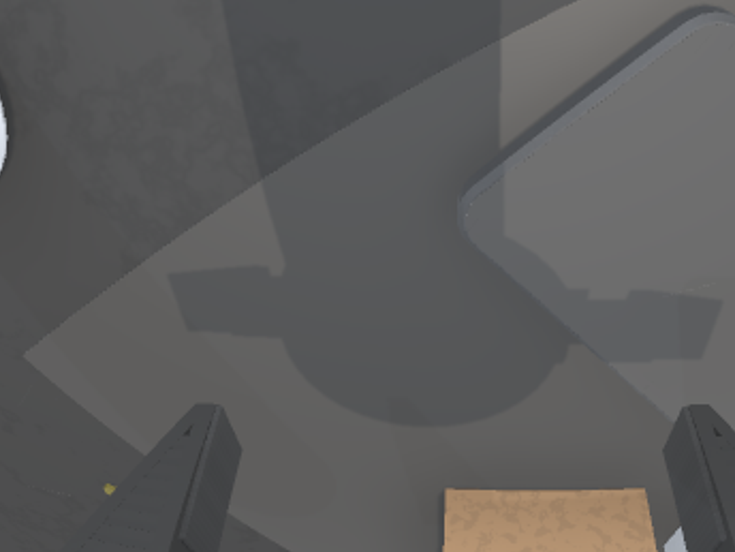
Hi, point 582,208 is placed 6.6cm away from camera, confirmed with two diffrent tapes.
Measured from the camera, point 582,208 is 6.6cm away.
